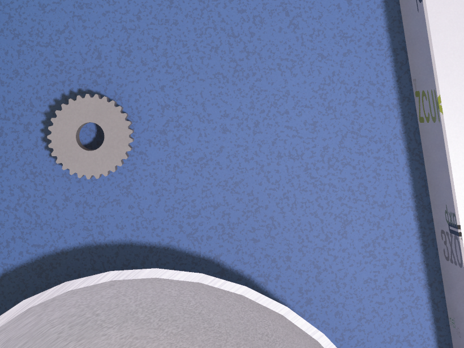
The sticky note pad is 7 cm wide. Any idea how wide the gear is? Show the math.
Depth: about 39.3 cm
Edges: (47, 136), (130, 136)
Apparent size = 130 - 47 = 83 px
Focal length: about 1140 px
Actual size = depth * apparent size / focal length = 39.3 * 83 / 1140 = 2.9 cm
